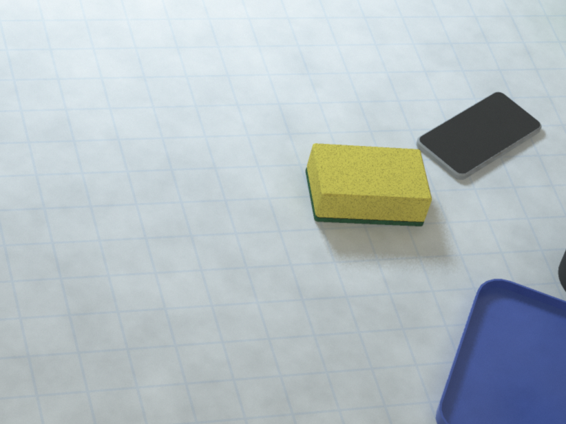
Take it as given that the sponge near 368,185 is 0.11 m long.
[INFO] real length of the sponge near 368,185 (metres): 0.11
